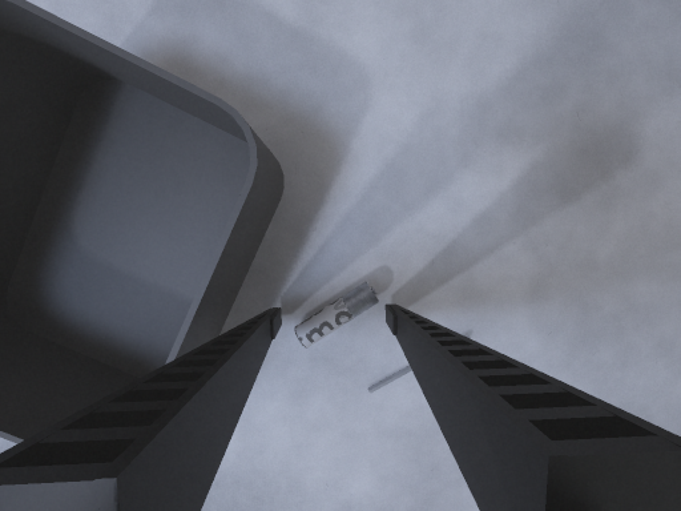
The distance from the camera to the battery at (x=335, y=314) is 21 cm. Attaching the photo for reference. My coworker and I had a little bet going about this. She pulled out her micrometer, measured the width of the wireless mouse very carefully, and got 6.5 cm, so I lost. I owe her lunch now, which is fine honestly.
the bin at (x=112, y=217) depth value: 21 cm
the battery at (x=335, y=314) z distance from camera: 21 cm
